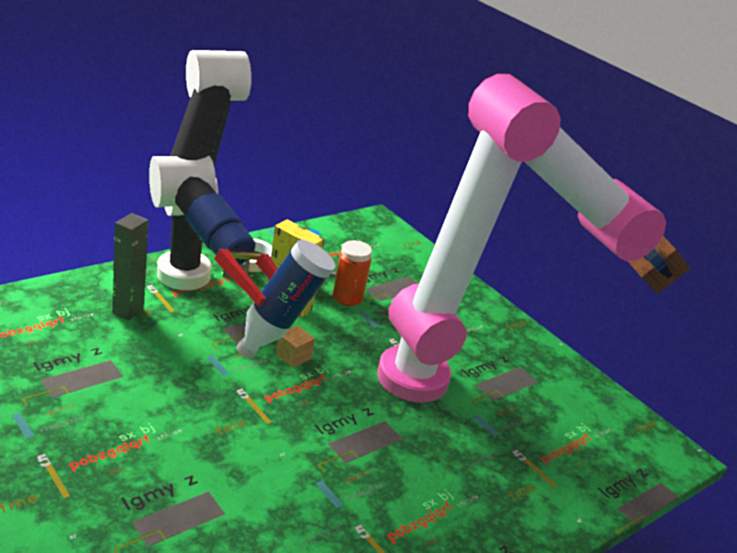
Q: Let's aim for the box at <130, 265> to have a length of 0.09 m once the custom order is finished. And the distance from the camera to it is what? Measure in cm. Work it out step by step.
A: True size ≈ 20.6 cm
Opposite edges: (128, 320), (131, 213)
Size in the image = √((131 − 128)² + (320 − 213)²) = 107 px
Focal length ≈ 890 px
Distance = focal length × true size / size in the image = 890 × 20.6 / 107 = 171.3 cm
